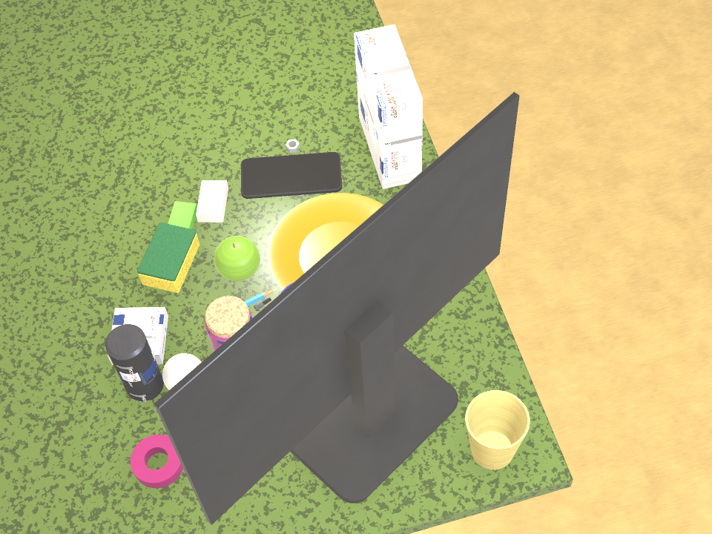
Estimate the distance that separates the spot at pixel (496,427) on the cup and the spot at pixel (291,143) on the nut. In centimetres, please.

It comes to 58.3cm.

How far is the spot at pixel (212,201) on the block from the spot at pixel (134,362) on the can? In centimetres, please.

Around 34.6cm.

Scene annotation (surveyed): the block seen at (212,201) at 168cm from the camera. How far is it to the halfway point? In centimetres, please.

That comes to 84cm.

